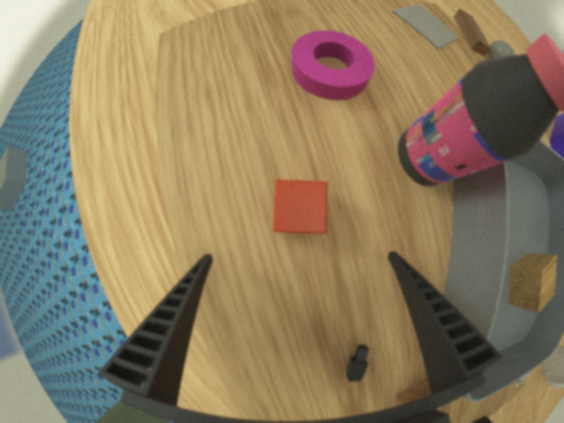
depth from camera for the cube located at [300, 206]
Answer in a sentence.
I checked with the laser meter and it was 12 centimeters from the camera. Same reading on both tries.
The camera is separated from the cube located at [300, 206] by 12 centimeters.
